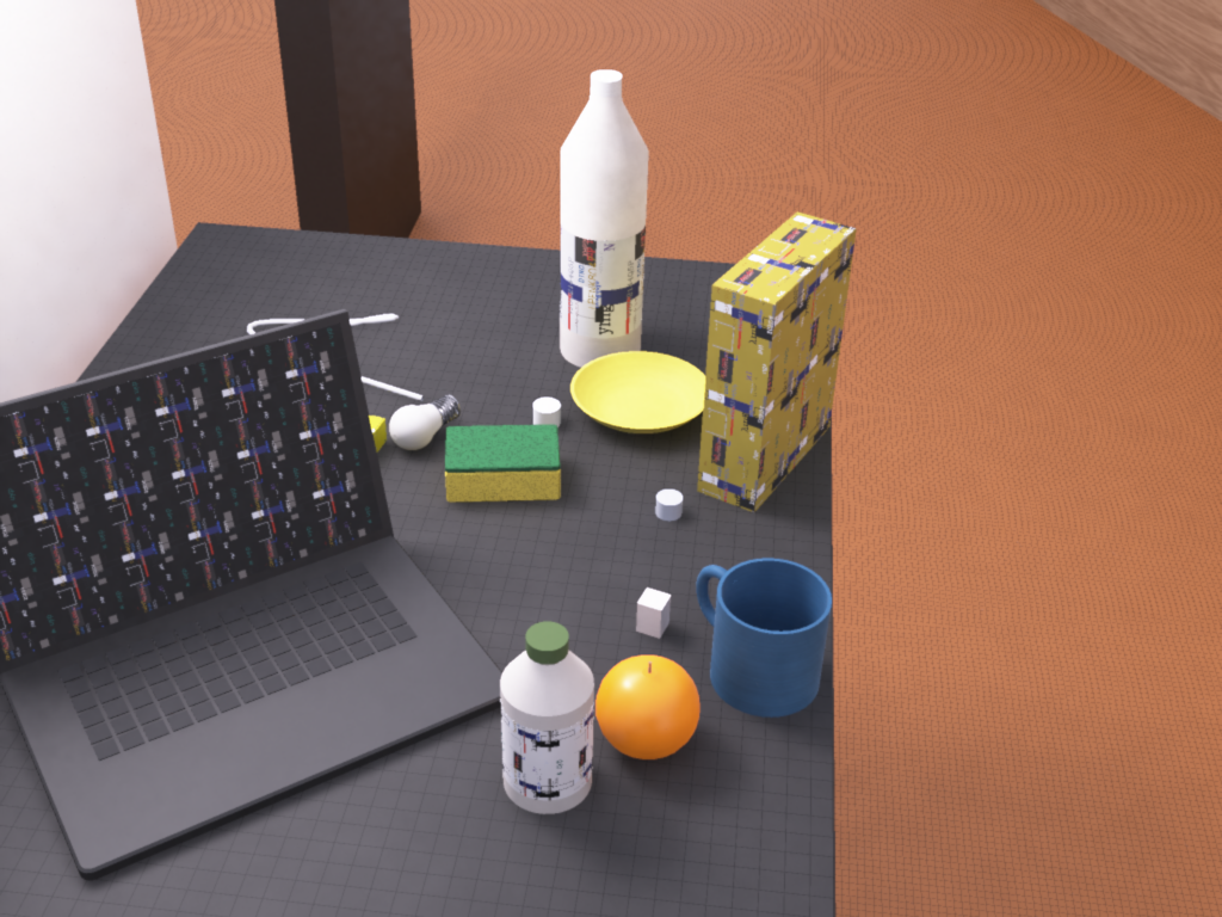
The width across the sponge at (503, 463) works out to 0.11 m.
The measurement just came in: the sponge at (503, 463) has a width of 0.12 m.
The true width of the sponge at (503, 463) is 0.12 m.
